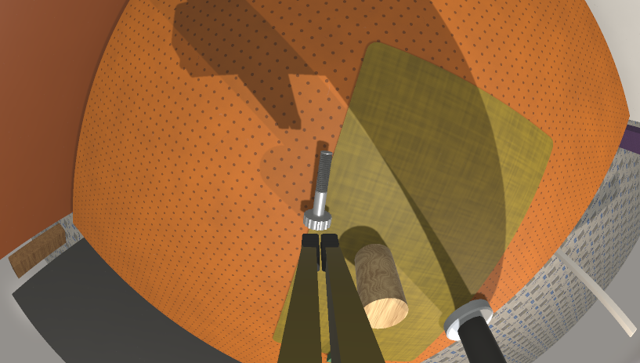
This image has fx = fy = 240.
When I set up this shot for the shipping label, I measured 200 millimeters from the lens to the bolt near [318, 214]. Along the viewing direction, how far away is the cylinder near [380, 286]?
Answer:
approx. 168 millimeters
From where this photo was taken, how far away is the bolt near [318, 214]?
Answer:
200 millimeters
